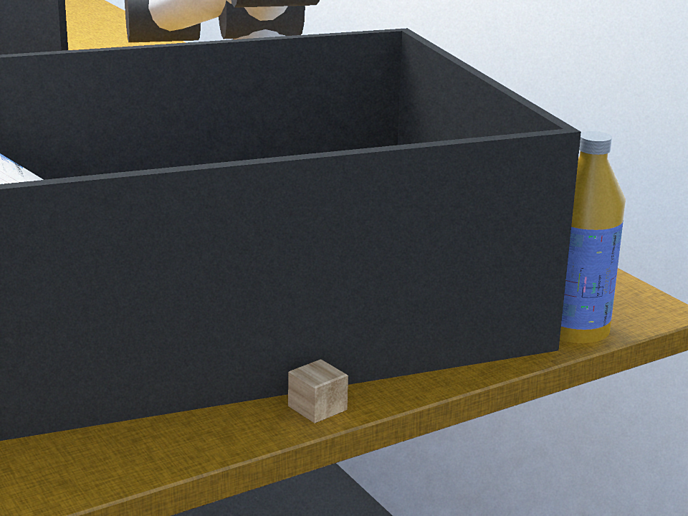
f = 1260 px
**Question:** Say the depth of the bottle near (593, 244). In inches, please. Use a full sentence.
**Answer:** The distance between the lens and the bottle near (593, 244) is 46.5 inches.

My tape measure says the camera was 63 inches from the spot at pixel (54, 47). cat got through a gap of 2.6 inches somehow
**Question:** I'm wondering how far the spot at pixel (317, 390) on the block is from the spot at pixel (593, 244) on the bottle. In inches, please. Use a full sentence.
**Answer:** Measured point to point, the spot at pixel (593, 244) on the bottle and the spot at pixel (317, 390) on the block are 12.7 inches apart.

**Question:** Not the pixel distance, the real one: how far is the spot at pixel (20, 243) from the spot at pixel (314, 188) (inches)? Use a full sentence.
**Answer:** The straight-line distance between the spot at pixel (20, 243) and the spot at pixel (314, 188) is 10 inches.

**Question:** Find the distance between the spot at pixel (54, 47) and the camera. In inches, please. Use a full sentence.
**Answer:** Relative to the camera, the spot at pixel (54, 47) sits at a depth of 63 inches.

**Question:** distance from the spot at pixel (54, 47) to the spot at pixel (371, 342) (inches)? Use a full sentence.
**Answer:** The vector from the spot at pixel (54, 47) to the spot at pixel (371, 342) has a length of 26.4 inches.

